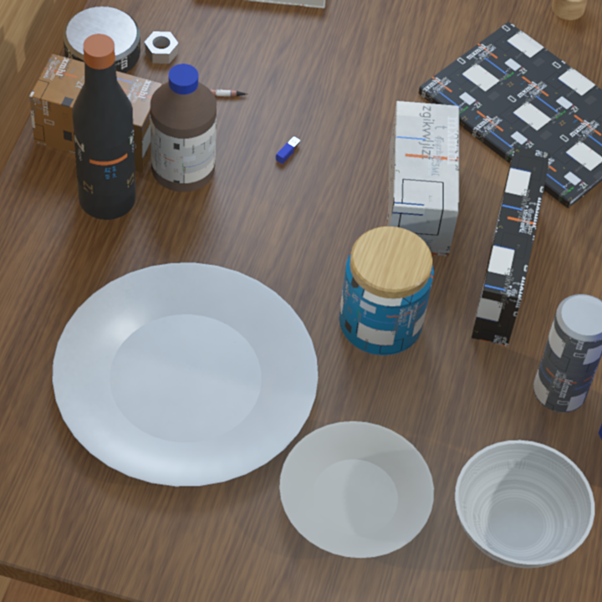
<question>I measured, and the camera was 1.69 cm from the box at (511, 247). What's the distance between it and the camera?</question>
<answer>1.69 cm can't be right. It looks like about 1.69 m.</answer>
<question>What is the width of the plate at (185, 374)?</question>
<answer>0.26 m.</answer>
